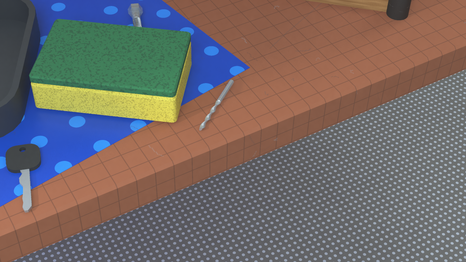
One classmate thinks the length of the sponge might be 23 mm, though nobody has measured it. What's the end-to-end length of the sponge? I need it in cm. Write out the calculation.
Depth ≈ 52.0 cm
Edge pixels: (35, 61), (187, 78)
Apparent size = √((187 - 35)² + (78 - 61)²) = 153 px
Focal length ≈ 800 px
Physical size = depth × apparent size / focal length = 52.0 × 153 / 800 = 9.9 cm
